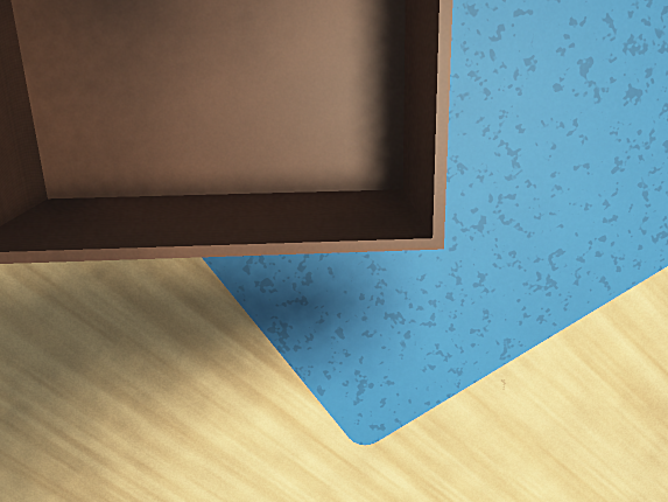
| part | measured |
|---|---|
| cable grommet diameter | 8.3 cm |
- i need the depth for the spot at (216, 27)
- Roughly 20.8 cm
